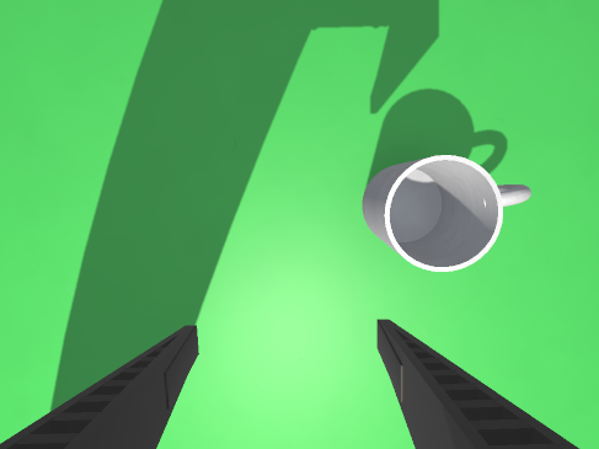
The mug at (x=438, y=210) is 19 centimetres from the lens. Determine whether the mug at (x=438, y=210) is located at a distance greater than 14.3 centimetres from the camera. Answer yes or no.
Yes
